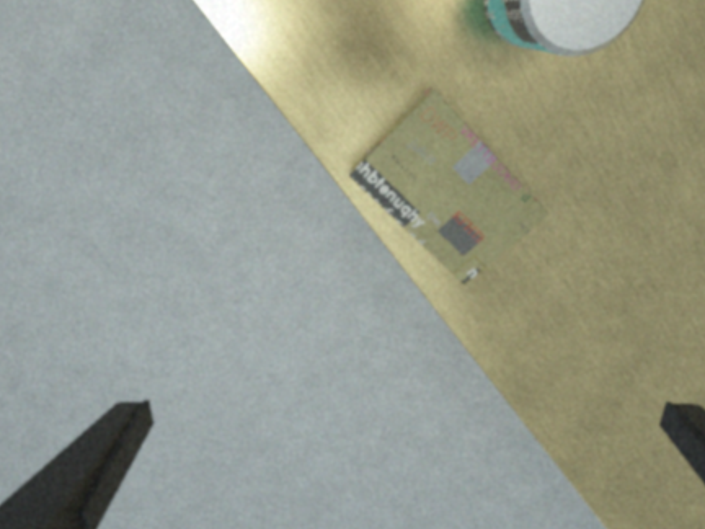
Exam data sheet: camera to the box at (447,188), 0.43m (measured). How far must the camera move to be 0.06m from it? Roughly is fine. 0.37m.
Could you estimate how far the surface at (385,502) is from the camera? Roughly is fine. ~1.66m.
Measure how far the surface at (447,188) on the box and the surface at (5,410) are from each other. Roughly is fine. ~1.62m.
